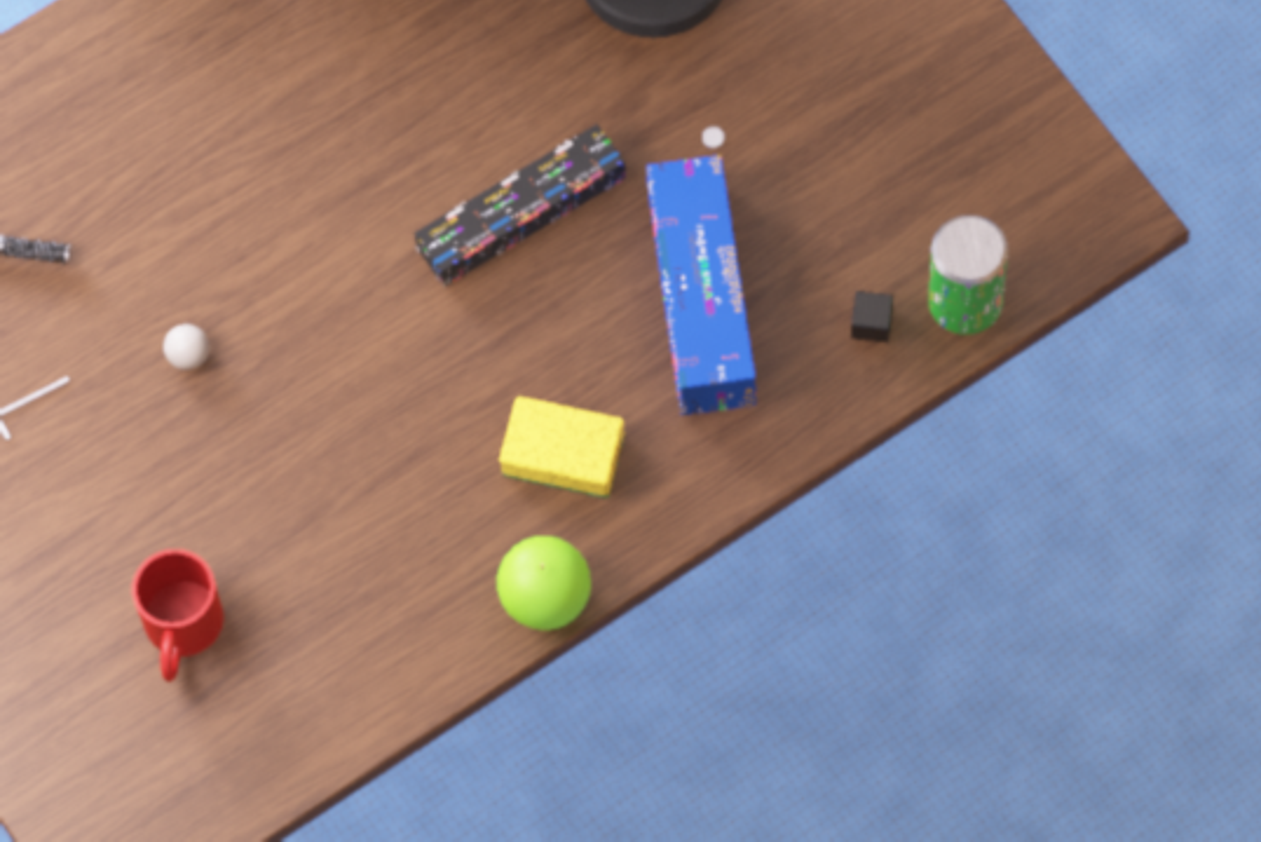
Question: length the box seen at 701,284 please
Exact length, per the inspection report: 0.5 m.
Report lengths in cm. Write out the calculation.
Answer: Real size = 50.0 cm (given)
Answer: 50.0 cm
